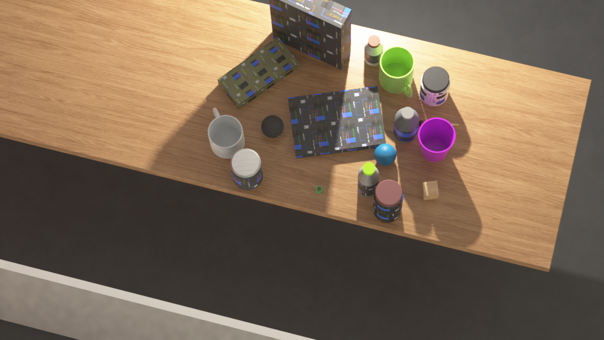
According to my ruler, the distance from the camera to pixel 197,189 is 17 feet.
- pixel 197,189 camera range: 17 feet.
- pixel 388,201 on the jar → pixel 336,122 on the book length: 1 foot.
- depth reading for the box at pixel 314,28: 14 feet.
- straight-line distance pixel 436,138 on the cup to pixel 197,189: 3 feet.
